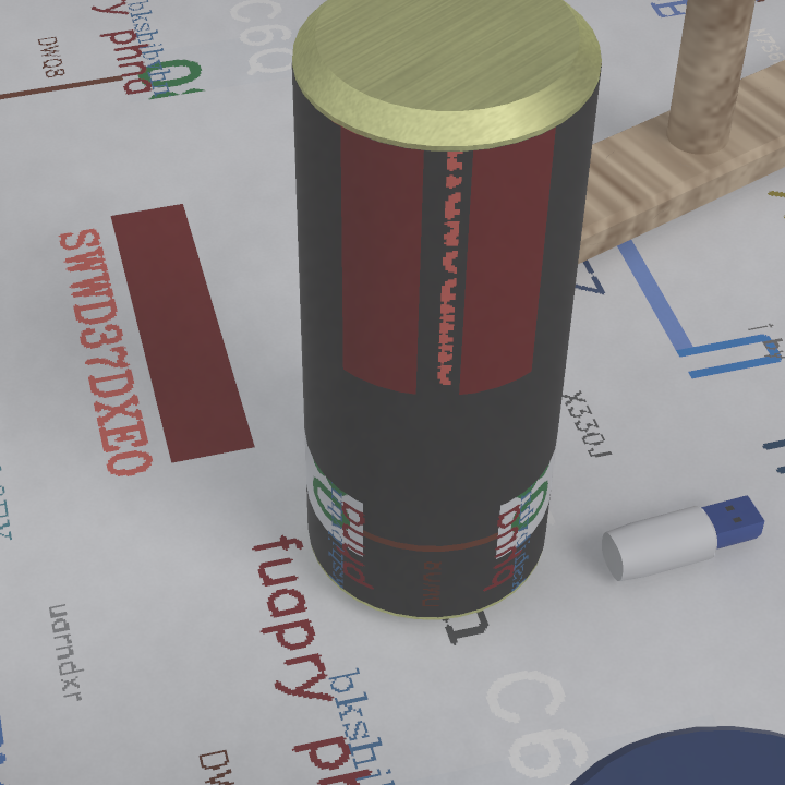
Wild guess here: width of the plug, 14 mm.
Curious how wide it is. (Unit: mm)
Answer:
The width across the plug works out to 12 mm.
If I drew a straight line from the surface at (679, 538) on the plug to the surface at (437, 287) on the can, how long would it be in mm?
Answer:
The surface at (679, 538) on the plug and the surface at (437, 287) on the can are 107 mm apart.
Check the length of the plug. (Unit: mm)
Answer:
The overall length of the plug works out to 36 mm.
